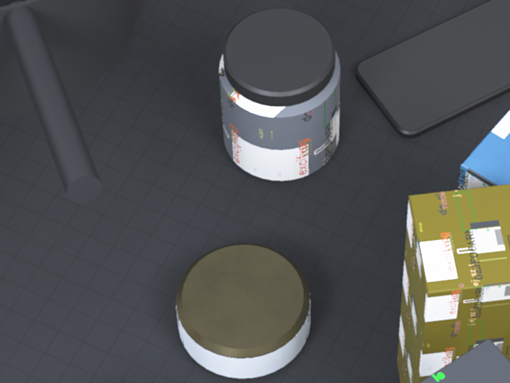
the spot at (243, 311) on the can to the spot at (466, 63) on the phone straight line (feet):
0.9
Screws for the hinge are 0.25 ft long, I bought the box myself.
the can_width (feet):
0.3
